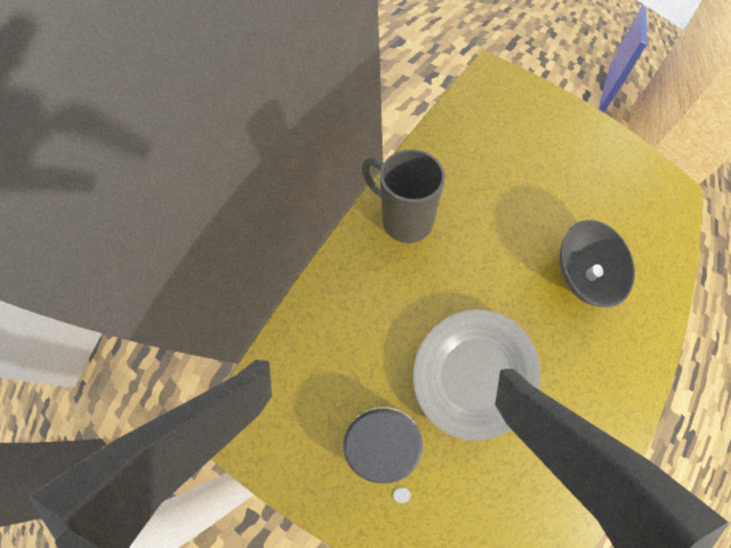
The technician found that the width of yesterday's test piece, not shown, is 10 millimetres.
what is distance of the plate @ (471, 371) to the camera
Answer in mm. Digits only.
372

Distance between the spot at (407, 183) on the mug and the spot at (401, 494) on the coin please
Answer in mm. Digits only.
377

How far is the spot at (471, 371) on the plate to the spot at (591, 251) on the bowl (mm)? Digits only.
244

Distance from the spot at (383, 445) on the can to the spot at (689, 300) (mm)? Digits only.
523

